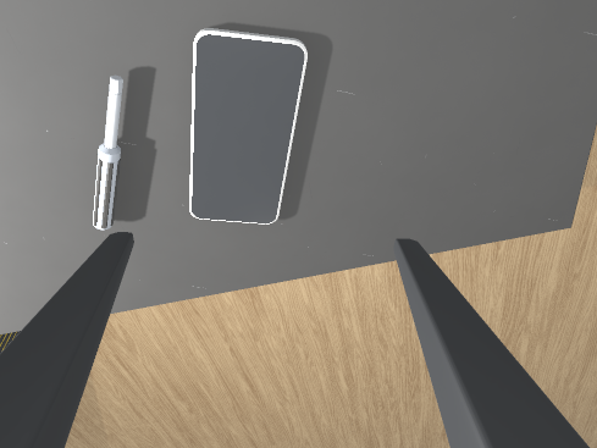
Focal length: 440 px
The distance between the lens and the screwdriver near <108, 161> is 30.7 cm.
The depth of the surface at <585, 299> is 200.8 cm.
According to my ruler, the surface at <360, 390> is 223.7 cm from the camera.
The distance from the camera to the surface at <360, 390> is 223.7 cm.
